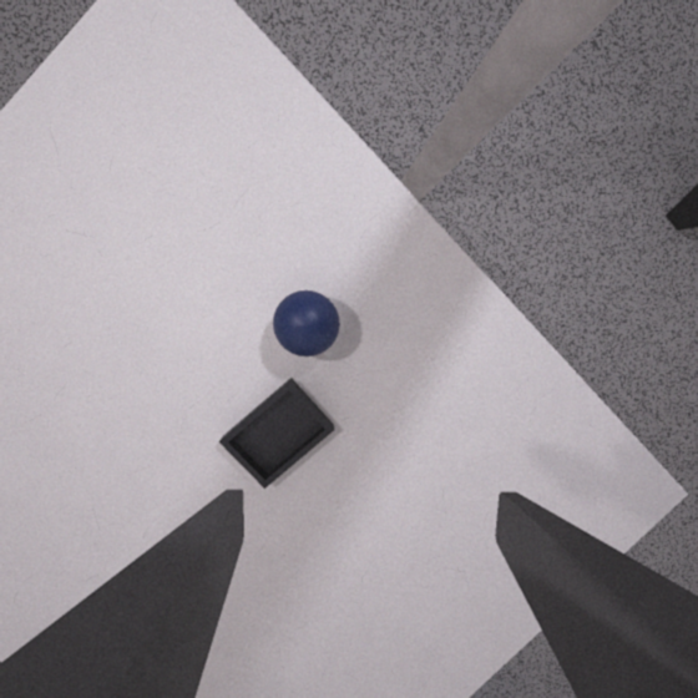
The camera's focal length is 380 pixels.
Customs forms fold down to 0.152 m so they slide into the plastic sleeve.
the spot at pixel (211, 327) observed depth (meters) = 0.404
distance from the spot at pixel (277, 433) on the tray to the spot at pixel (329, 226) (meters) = 0.233
